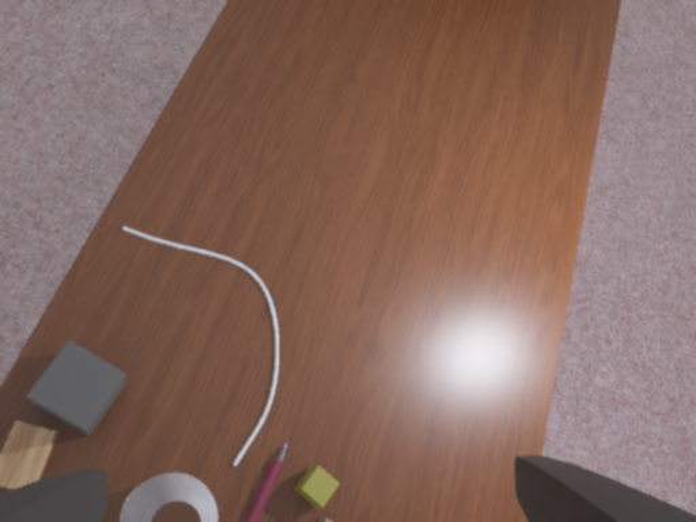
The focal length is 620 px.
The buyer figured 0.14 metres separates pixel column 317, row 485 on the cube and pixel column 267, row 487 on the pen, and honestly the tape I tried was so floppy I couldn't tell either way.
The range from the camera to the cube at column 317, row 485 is 0.588 metres.
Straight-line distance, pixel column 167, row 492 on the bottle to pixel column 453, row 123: 0.601 metres.
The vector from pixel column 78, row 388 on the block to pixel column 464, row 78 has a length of 0.636 metres.
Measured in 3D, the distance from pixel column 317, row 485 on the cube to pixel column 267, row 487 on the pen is 0.048 metres.
